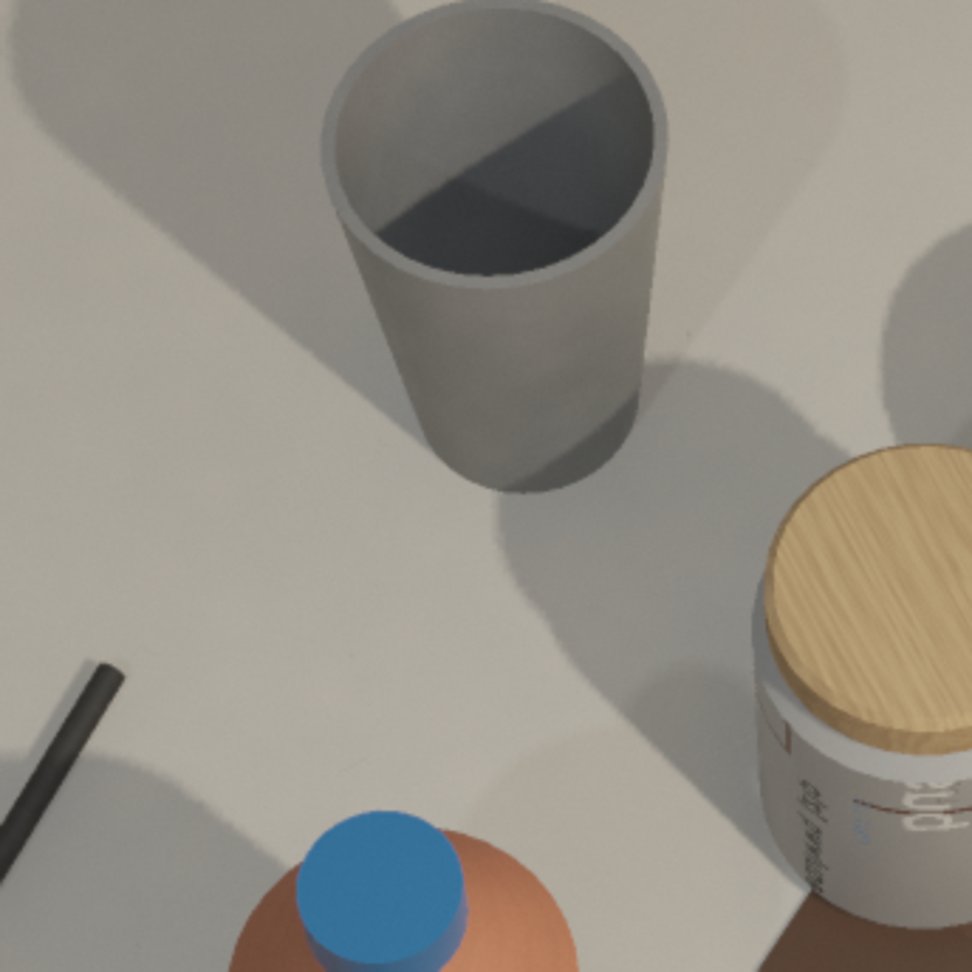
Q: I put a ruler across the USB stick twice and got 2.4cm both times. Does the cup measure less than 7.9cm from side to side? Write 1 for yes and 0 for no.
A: 1
